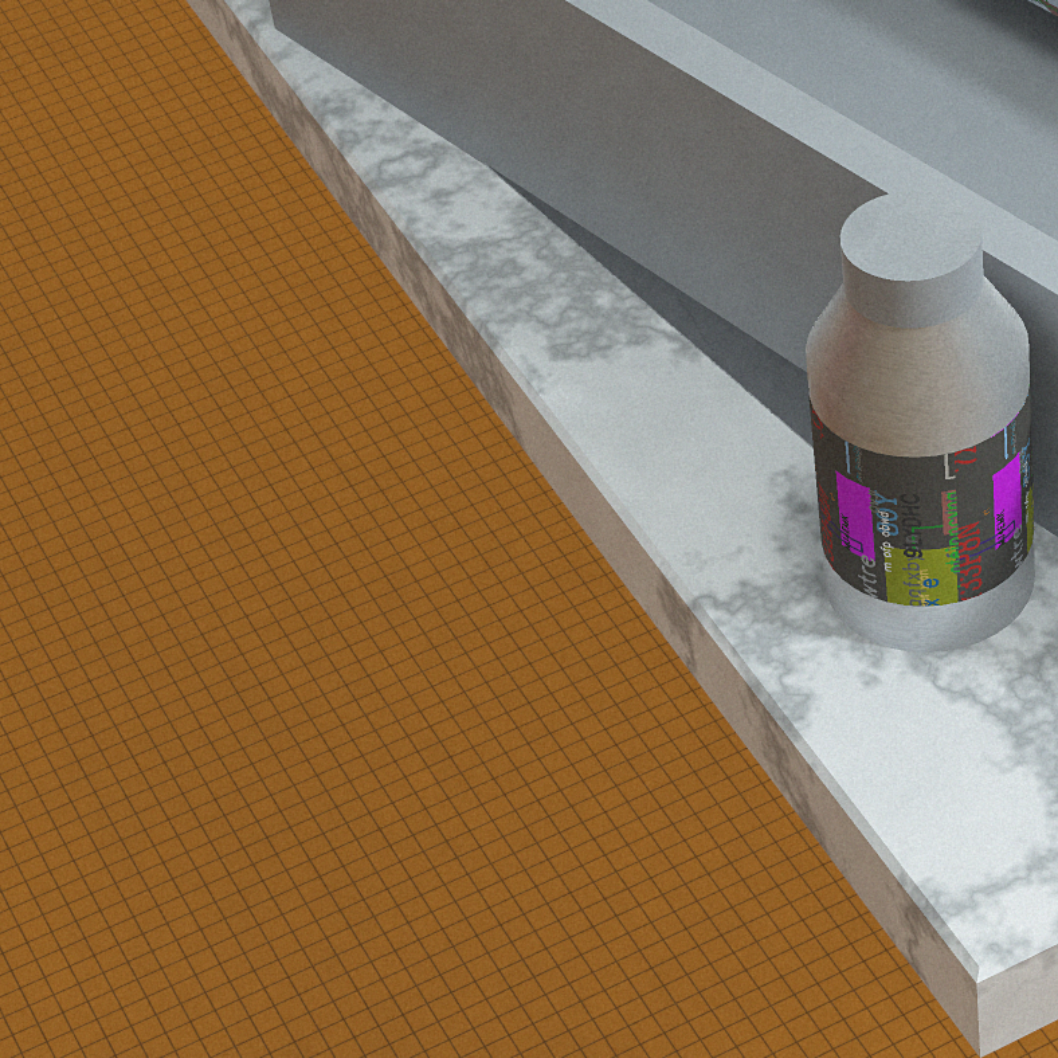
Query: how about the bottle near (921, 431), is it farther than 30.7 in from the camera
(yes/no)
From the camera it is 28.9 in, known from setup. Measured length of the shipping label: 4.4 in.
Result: No
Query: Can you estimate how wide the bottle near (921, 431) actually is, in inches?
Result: 1.9 in
